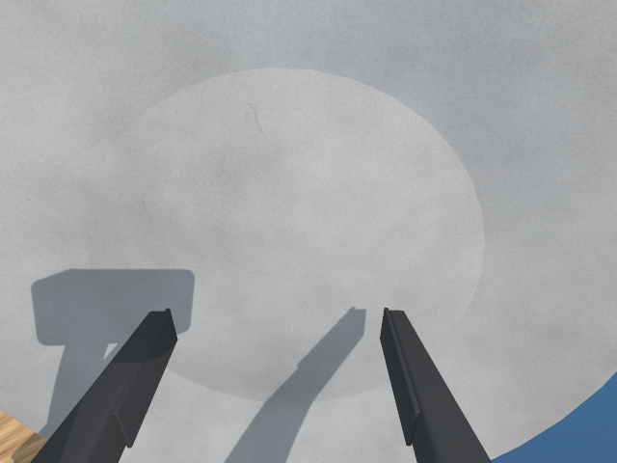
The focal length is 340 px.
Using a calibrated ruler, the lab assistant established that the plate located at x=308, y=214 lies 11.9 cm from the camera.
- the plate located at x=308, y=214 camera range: 11.9 cm
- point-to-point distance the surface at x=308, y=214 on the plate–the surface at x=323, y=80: 4.3 cm
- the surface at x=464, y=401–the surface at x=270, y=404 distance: 9 cm
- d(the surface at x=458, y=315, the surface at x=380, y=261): 4.4 cm
